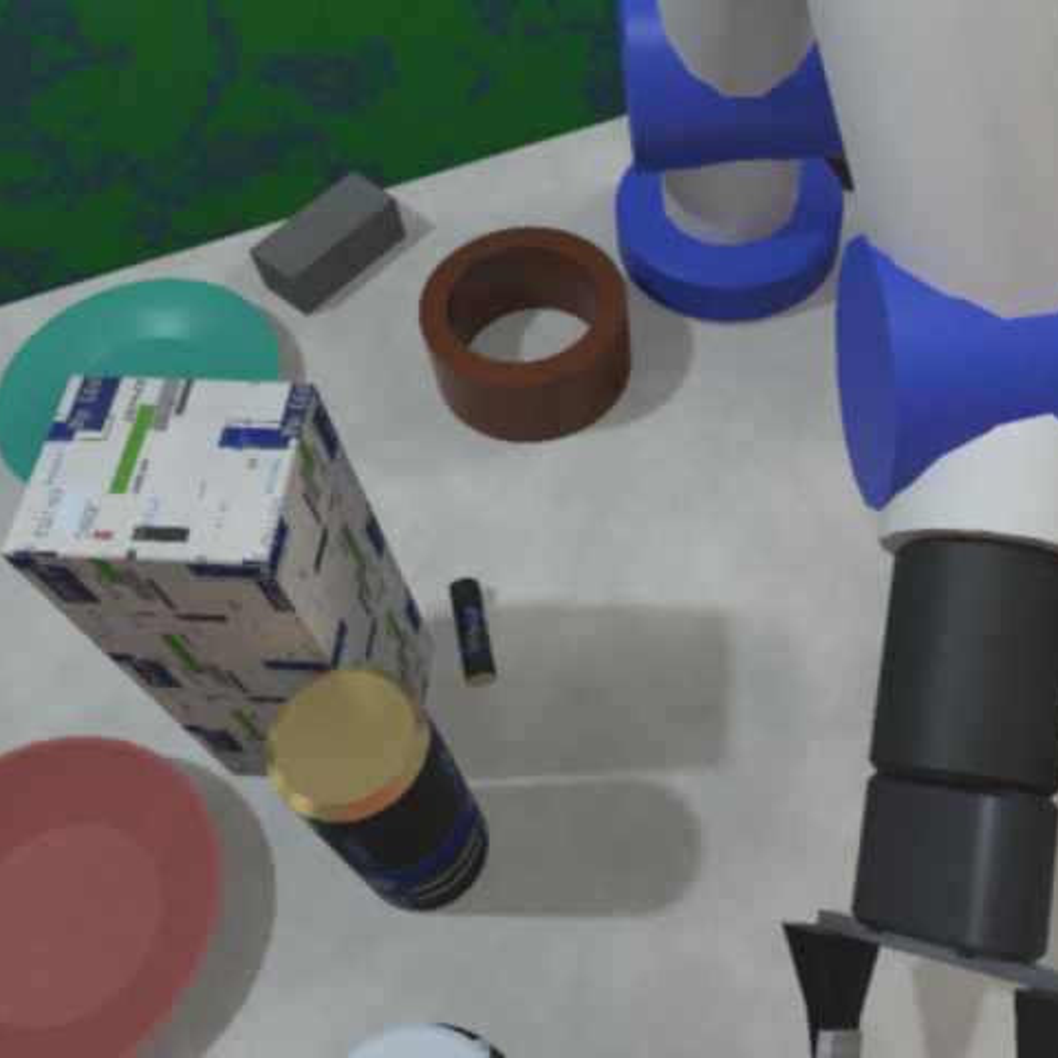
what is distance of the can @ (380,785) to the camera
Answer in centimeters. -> 36.5 centimeters or so.
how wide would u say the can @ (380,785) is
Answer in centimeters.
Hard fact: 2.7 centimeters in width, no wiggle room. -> 2.7 centimeters
